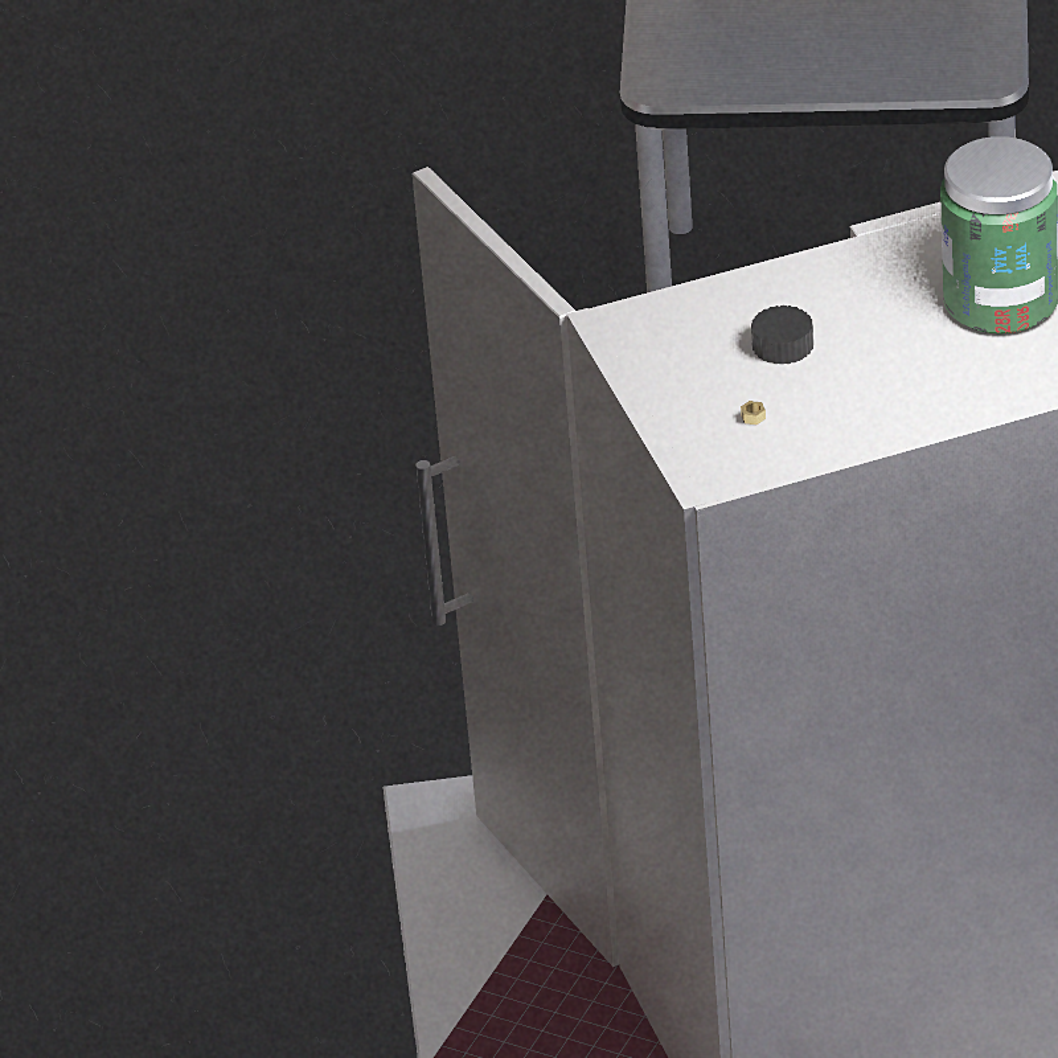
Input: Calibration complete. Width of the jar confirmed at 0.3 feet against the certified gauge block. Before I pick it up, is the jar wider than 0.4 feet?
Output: No.
